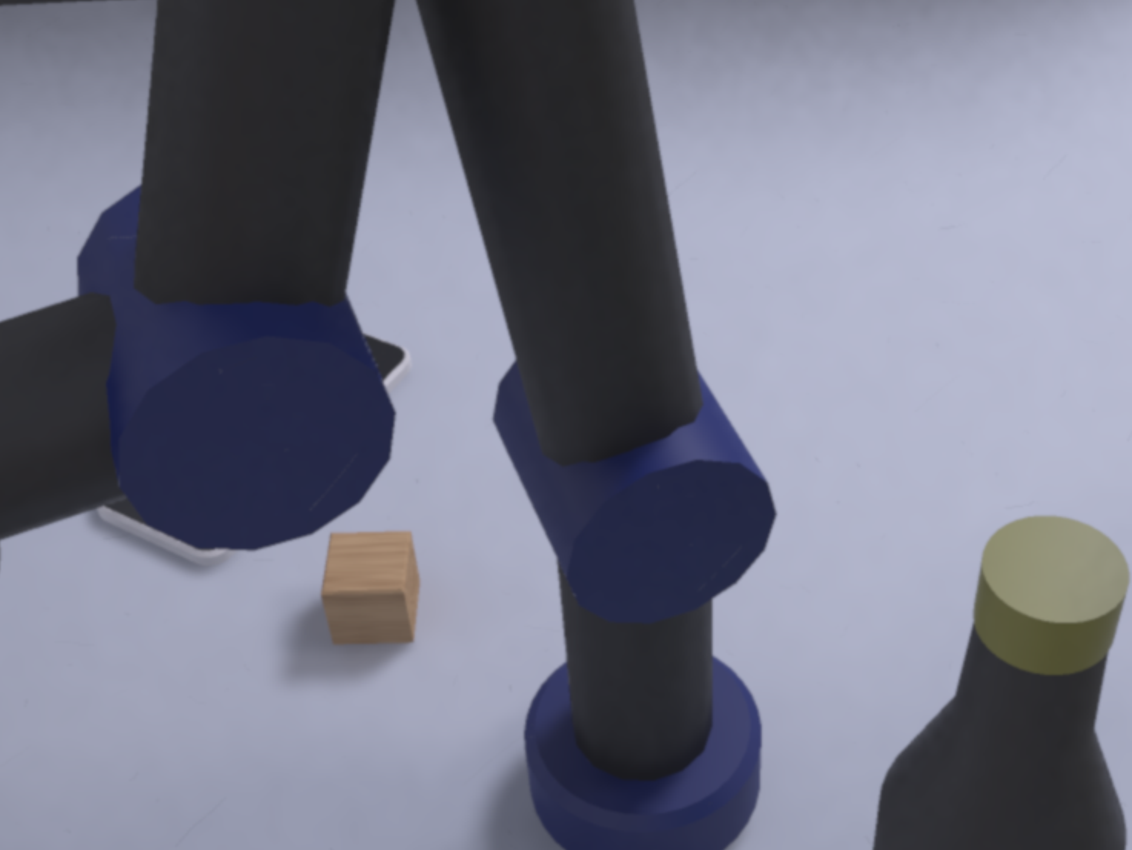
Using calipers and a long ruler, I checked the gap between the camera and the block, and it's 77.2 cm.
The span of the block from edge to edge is 4.4 cm.
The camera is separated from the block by 77.2 cm.
